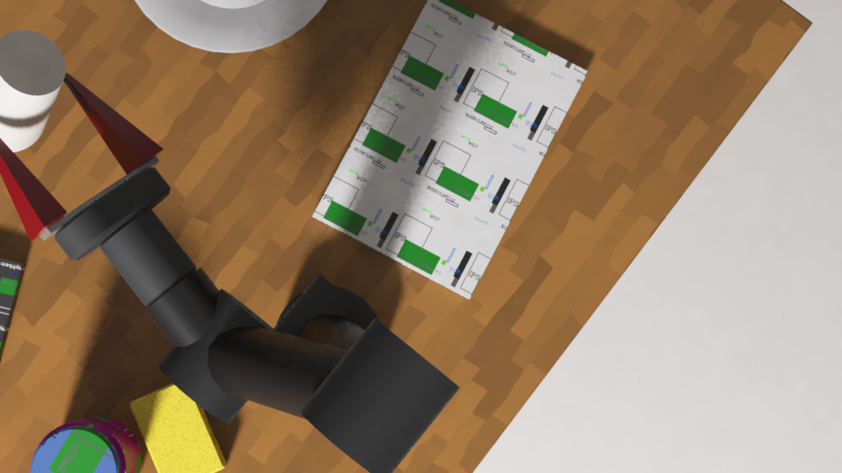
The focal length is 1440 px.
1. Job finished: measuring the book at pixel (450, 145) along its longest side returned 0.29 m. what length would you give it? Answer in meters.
0.29 m
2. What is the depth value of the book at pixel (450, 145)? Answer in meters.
Approximately 1.62 m
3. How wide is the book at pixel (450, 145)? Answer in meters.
Approximately 0.2 m
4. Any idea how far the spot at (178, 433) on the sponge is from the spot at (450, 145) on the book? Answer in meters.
Approximately 0.44 m
